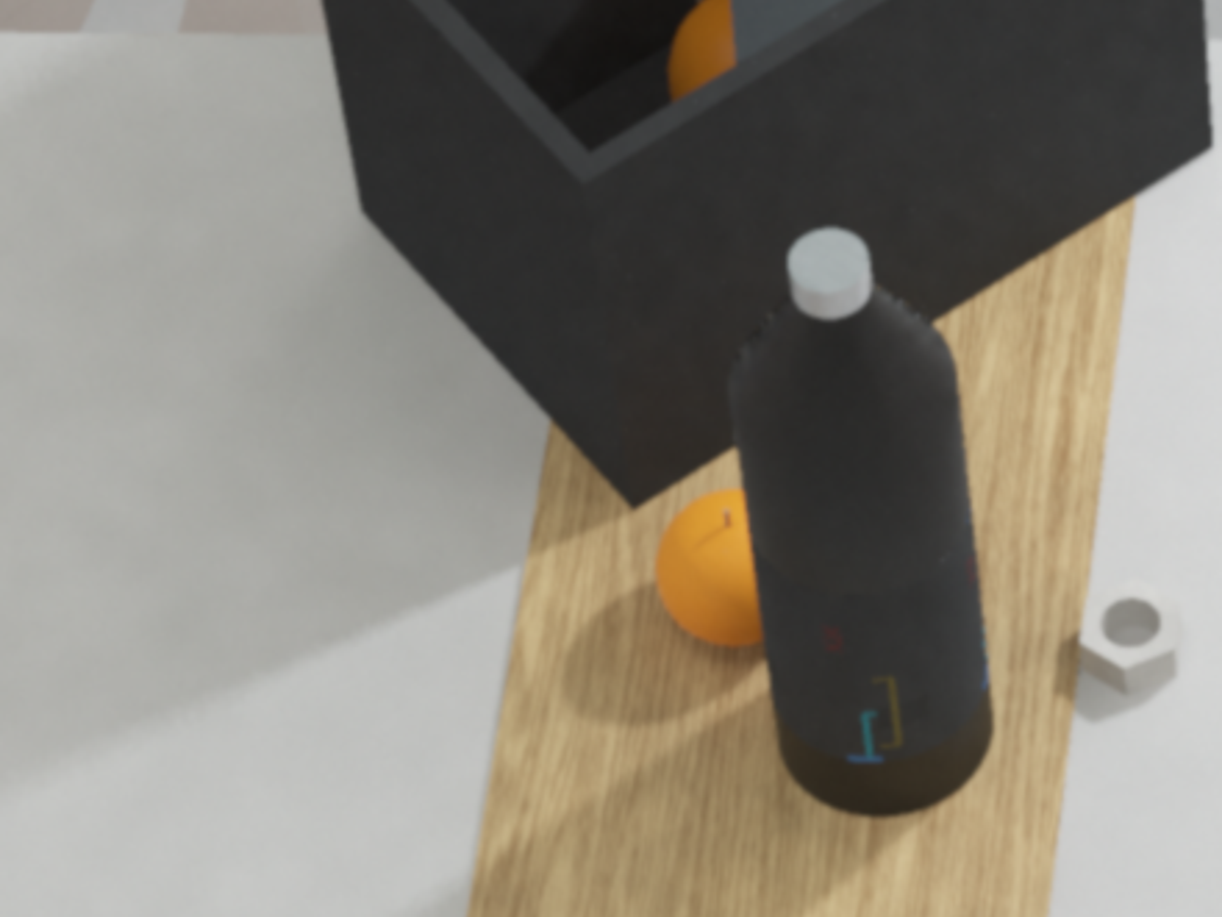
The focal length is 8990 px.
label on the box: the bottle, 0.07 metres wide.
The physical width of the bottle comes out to 0.07 metres.
